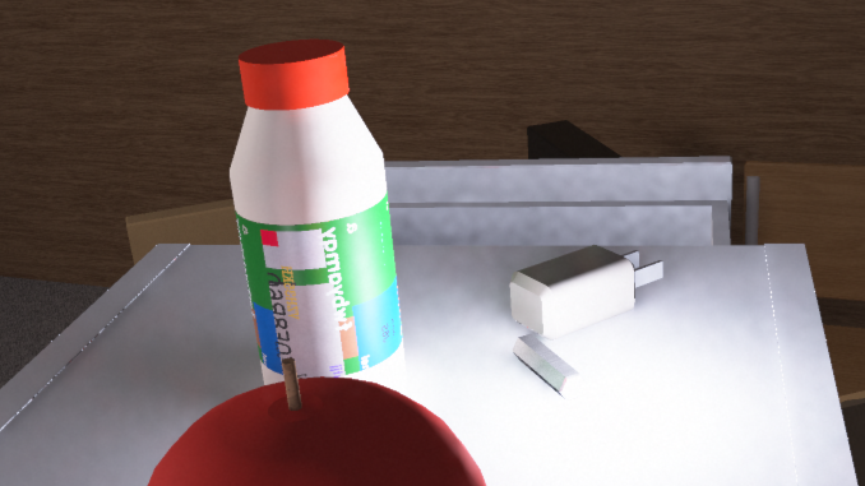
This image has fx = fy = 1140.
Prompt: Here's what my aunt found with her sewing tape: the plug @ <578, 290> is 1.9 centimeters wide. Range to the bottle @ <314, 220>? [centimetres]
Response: 23.2

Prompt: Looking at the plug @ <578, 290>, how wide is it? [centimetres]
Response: 1.9

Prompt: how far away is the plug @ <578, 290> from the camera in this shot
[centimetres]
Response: 27.4

